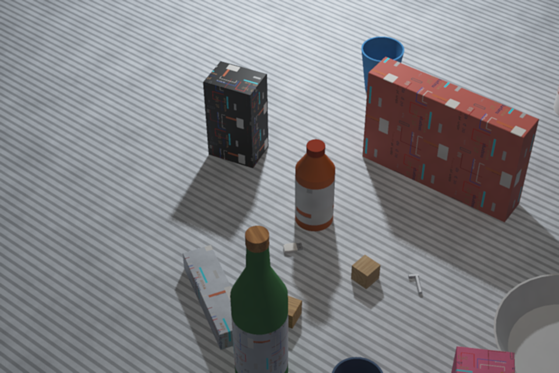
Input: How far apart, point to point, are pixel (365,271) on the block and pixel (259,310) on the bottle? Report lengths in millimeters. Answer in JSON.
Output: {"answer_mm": 306}
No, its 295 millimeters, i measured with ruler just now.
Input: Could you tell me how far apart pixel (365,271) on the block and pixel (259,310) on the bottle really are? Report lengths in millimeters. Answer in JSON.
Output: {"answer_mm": 295}
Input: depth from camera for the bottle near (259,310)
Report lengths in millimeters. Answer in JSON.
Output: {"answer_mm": 1179}
